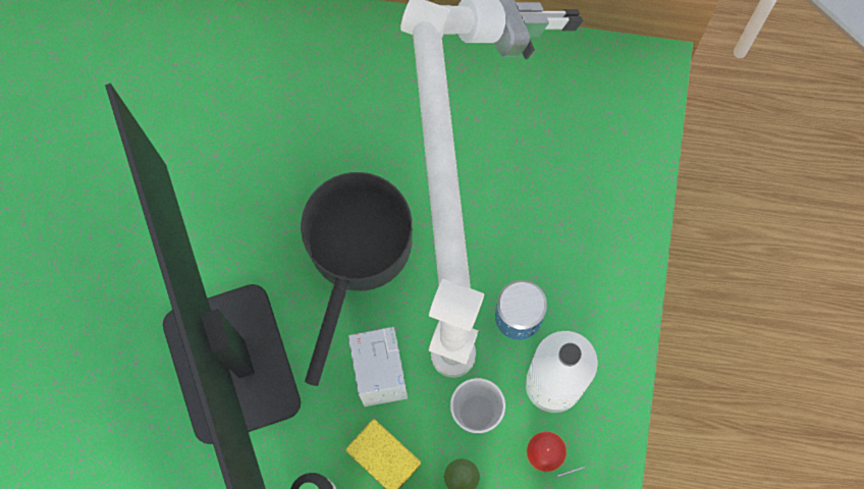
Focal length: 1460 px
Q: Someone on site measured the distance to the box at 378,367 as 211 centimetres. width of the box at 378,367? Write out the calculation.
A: Distance ~ 211.0 cm (from the question)
Endpoints: (354, 371), (400, 362)
Span in pixels = sqrt((400 - 354)**2 + (371 - 362)**2) = 47 px
Actual span = distance * span in pixels / focal length = 211.0 * 47 / 1460 = 6.8 cm
